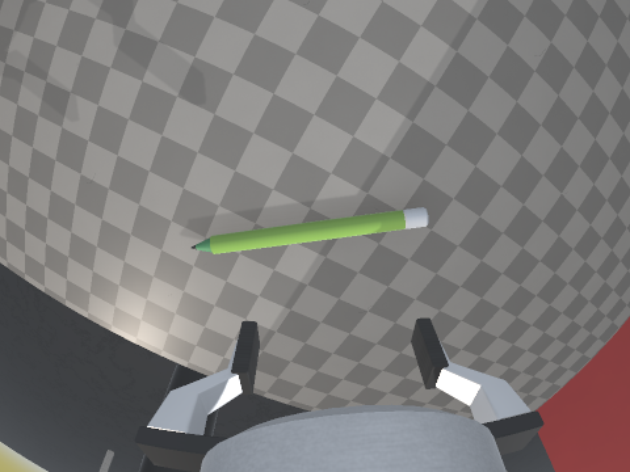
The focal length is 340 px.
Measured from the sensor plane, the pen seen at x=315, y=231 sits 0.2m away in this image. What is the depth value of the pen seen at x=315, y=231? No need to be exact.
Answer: 0.2m
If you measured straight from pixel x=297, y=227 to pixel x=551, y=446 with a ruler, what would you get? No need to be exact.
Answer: Around 0.62m
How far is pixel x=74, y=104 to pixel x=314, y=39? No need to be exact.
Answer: Around 0.16m
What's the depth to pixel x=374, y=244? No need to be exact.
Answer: Around 0.22m
